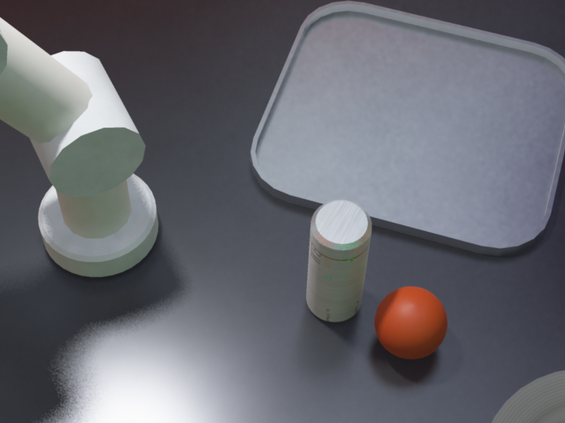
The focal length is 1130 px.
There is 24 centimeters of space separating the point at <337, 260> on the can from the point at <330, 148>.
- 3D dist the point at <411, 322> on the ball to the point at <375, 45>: 40 centimeters
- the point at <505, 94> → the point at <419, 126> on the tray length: 10.9 centimeters
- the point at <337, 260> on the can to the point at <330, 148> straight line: 24 centimeters
